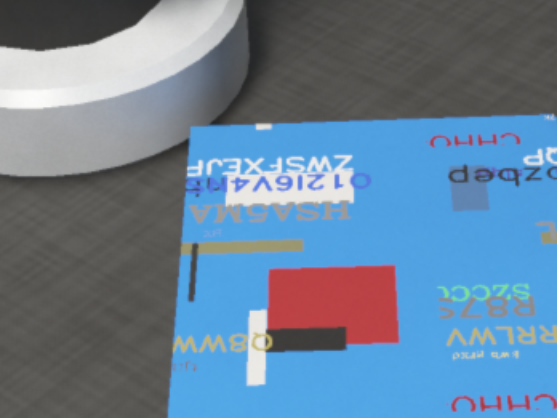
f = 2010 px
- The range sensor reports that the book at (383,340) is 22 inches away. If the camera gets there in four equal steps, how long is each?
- 5.5 inches
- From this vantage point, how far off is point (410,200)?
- About 24 inches
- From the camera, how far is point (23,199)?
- About 25.2 inches
